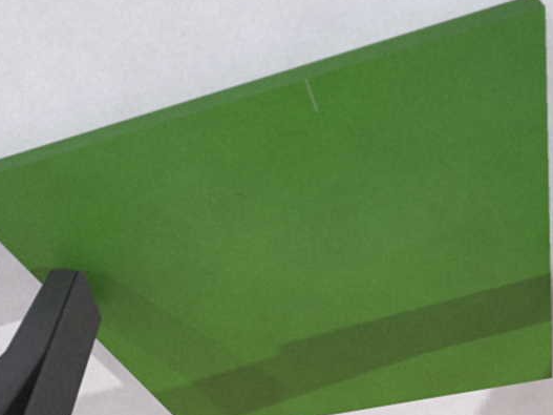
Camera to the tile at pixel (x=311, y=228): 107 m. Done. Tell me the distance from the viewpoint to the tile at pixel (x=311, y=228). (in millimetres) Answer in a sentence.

Roughly 107 millimeters. The 107 m figure must have the wrong number or unit.

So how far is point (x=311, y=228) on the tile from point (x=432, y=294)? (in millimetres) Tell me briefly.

Somewhere around 34 millimeters.

